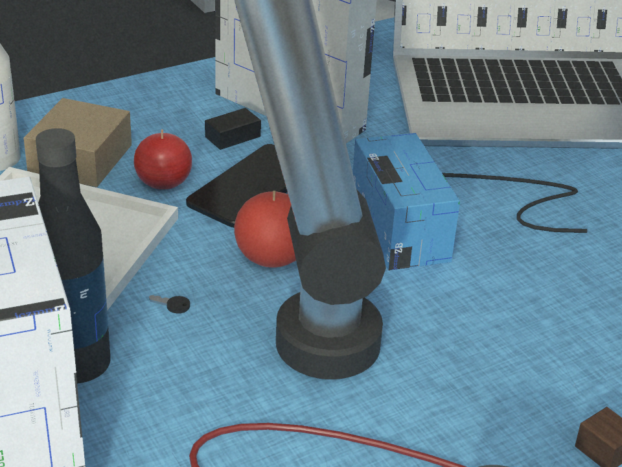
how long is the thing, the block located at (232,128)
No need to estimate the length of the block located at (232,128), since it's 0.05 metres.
0.05 metres
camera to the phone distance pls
approximately 0.98 metres
